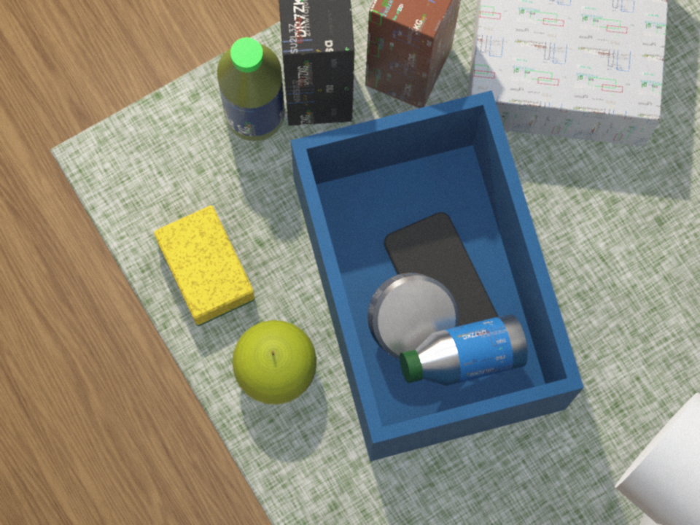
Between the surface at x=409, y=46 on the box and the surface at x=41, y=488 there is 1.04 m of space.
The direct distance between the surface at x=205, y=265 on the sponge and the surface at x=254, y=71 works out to 0.2 m.
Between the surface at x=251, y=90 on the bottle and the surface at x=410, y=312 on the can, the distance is 0.26 m.
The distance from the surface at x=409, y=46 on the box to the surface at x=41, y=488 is 1.04 m.
